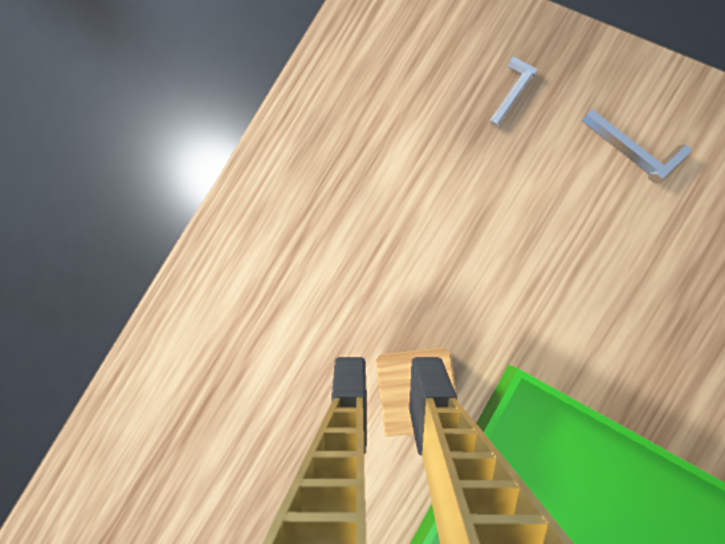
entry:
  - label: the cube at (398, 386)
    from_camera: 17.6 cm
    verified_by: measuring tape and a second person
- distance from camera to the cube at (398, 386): 17.6 cm.
